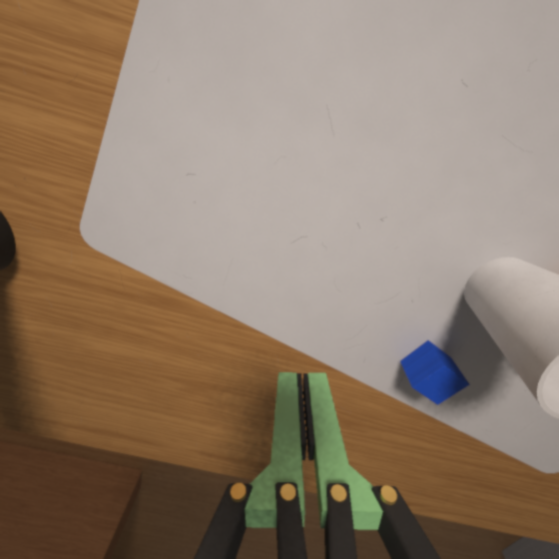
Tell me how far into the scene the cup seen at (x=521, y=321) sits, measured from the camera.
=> Along the camera's viewing axis, the cup seen at (x=521, y=321) is 19 cm out.
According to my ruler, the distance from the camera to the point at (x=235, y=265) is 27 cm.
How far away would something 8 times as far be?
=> It works out to 216 cm.
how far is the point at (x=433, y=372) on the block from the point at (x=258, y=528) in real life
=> Measured point to point, the point at (x=433, y=372) on the block and the point at (x=258, y=528) are 219.4 cm apart.
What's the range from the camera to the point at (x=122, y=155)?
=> Along the camera's viewing axis, the point at (x=122, y=155) is 23 cm out.
